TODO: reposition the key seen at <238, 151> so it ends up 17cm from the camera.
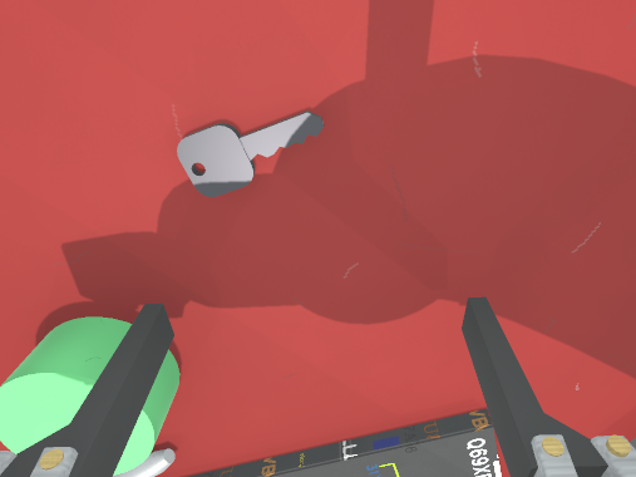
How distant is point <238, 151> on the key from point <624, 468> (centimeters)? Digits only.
12.4
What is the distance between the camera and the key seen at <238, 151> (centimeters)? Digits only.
12.5
